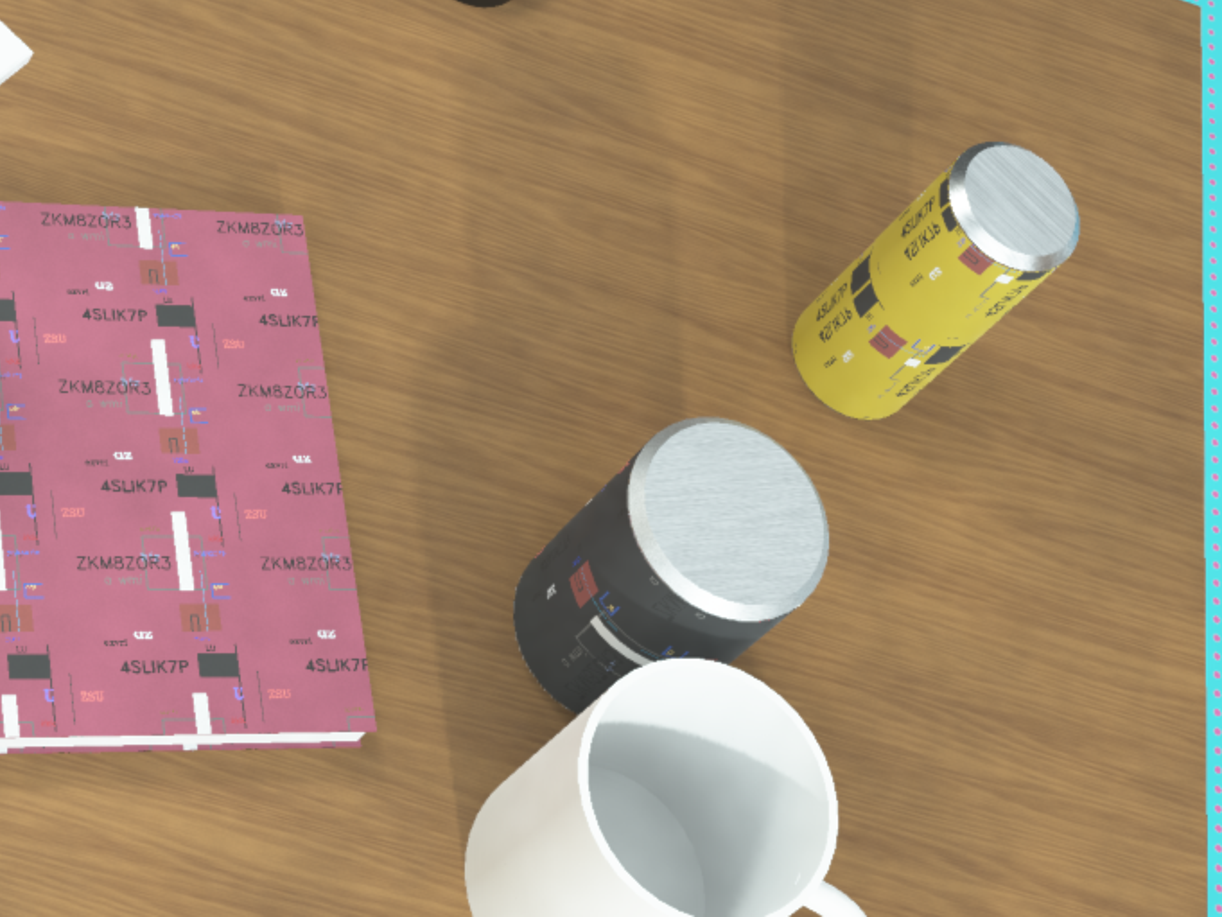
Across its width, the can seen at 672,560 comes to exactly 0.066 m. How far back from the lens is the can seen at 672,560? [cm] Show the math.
True span = 6.6 cm (your figure)
Edge pixels: (593, 497), (745, 650)
Span in the image = √((745 - 593)² + (650 - 497)²) = 216 px
Focal length ≈ 3230 px
Depth = focal length · true span / span in the image = 3230 · 6.6 / 216 = 98.7 cm
